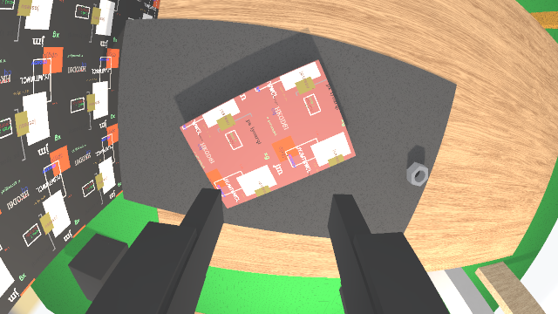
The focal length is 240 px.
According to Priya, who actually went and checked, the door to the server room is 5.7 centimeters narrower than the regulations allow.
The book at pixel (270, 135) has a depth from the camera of 35.5 centimeters.
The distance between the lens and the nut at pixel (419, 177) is 40.1 centimeters.
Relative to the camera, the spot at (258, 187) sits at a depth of 38.4 centimeters.
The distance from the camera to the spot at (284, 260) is 47.9 centimeters.
